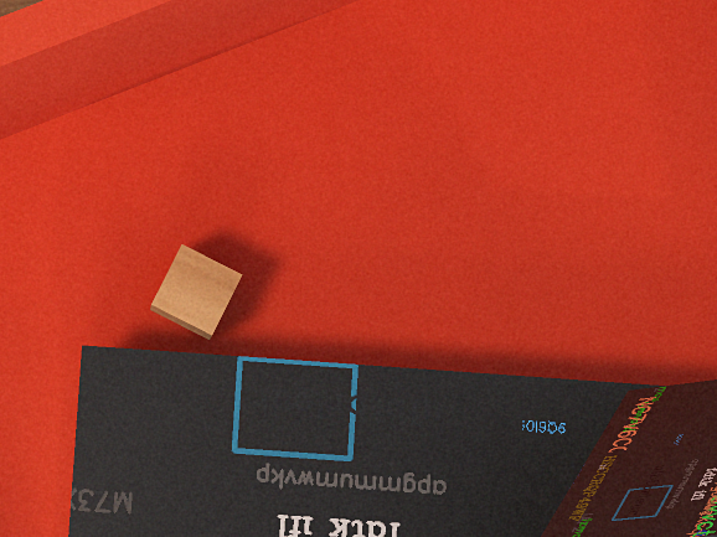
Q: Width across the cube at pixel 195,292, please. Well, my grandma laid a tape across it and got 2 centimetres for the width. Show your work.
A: Physical span ≈ 2.0 cm (given)
There's nothing to calculate: the width is 2.0 cm.
